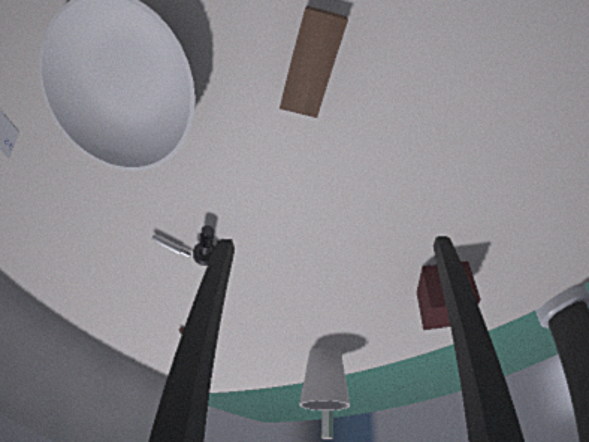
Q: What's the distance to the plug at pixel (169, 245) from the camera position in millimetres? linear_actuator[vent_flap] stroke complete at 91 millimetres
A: Seen from the camera, the plug at pixel (169, 245) lies at a depth of 306 millimetres.
